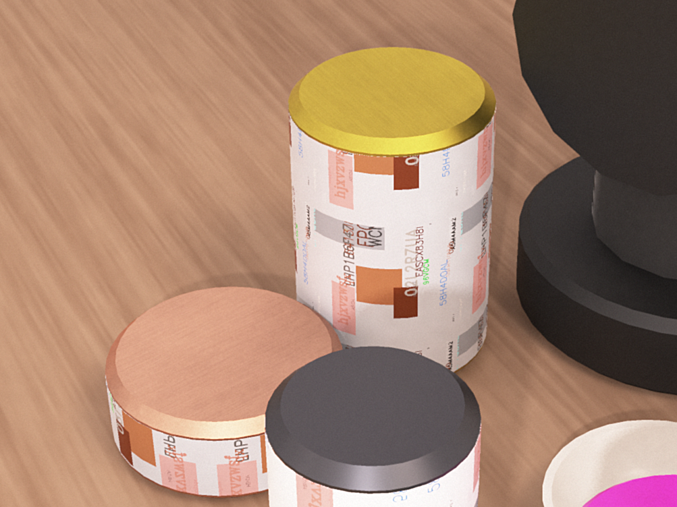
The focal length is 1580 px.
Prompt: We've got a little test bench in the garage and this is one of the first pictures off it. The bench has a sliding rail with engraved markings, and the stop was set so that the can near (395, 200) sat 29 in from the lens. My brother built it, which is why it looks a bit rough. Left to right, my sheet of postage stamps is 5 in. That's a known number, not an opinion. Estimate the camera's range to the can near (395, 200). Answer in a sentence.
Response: Seen from the camera, the can near (395, 200) lies at a depth of 29 in.

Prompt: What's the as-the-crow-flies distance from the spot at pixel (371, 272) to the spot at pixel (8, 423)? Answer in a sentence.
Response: Between the spot at pixel (371, 272) and the spot at pixel (8, 423), the distance is 8 in.

